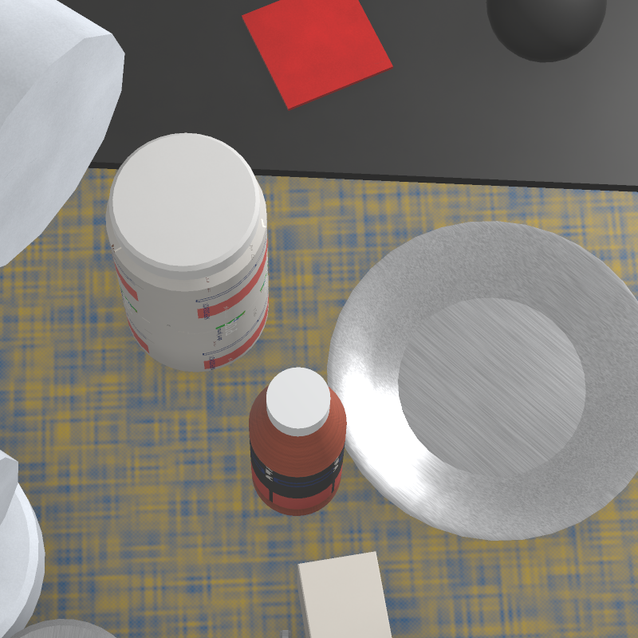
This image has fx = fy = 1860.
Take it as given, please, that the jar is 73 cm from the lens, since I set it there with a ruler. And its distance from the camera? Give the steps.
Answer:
Depth = 73.0 cm (as stated)
So the depth is 73.0 cm.
